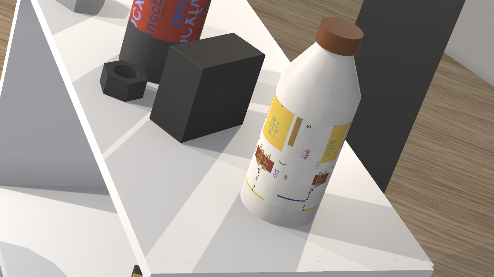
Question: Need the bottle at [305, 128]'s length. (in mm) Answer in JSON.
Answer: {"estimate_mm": 154}

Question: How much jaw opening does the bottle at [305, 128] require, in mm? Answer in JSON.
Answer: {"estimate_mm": 56}

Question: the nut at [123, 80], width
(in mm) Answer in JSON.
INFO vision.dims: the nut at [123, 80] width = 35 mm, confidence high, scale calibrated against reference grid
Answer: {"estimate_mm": 35}

